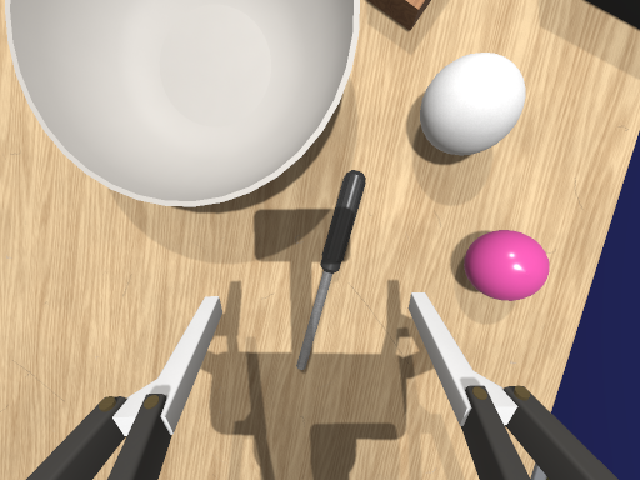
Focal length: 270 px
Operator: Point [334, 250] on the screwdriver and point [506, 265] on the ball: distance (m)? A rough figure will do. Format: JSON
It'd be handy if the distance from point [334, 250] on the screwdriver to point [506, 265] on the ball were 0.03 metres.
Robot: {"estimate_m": 0.1}
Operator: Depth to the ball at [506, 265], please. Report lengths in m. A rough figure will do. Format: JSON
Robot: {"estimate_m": 0.15}
